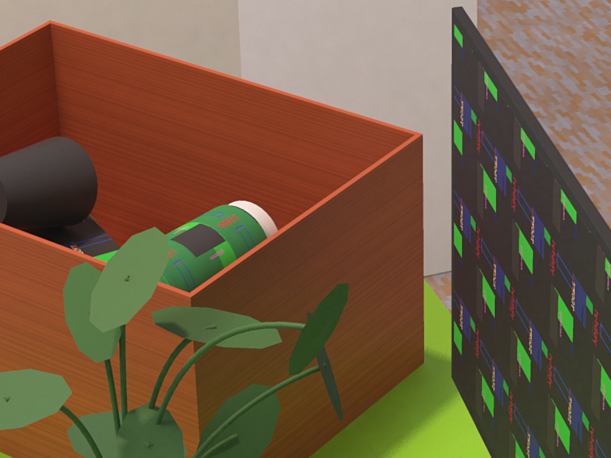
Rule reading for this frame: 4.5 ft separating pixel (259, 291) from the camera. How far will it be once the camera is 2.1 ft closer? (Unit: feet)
2.4
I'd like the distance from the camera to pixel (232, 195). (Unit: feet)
5.2
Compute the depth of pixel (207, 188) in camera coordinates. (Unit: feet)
5.3
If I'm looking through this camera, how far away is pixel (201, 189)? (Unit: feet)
5.3
